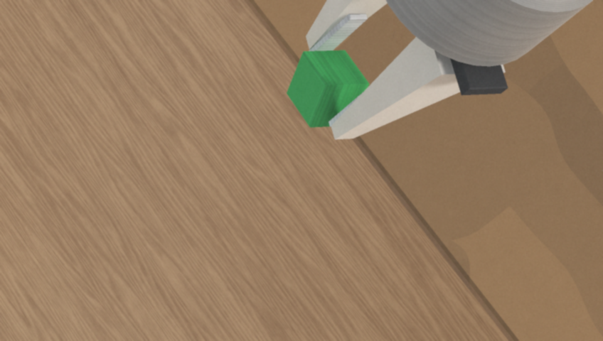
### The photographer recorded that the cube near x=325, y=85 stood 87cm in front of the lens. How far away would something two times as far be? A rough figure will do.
174cm

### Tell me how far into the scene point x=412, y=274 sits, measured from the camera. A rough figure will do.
194cm

